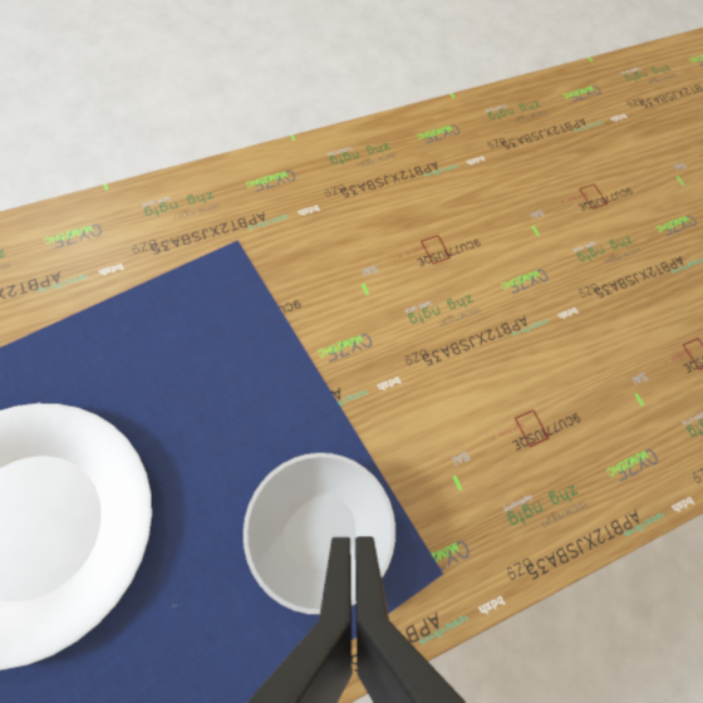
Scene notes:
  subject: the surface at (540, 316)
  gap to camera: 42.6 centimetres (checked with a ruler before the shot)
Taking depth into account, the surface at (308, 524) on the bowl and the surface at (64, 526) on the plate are 16 centimetres apart.
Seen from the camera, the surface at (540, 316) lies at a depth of 42.6 centimetres.
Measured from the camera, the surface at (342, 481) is 35.2 centimetres away.
